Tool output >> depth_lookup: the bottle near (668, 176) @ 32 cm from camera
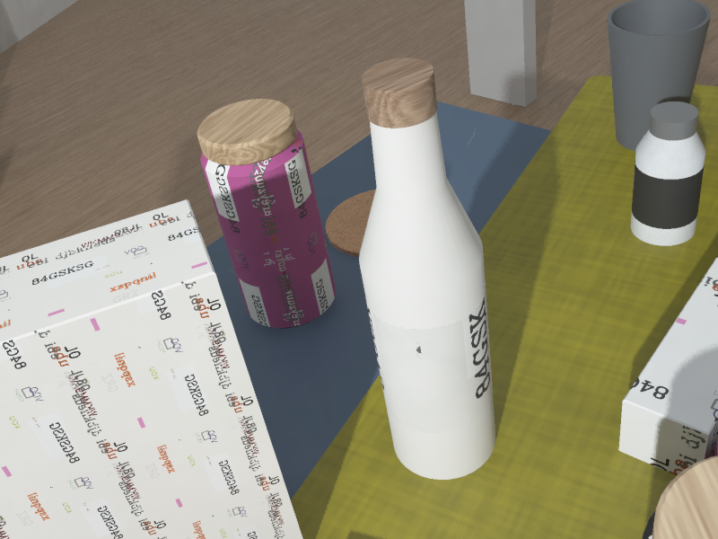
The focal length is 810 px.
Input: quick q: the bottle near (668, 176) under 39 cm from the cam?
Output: Yes.
